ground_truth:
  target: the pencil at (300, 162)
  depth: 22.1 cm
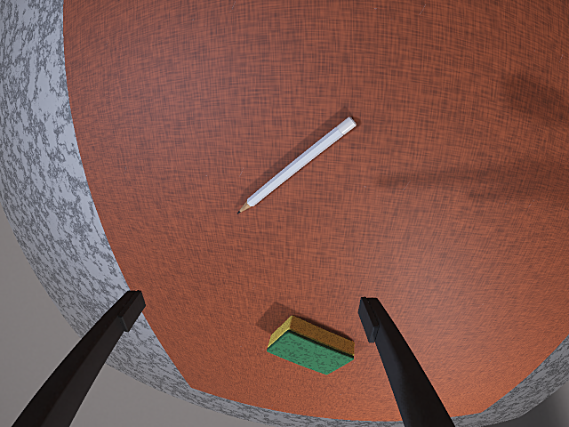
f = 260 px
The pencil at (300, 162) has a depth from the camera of 22.1 cm.
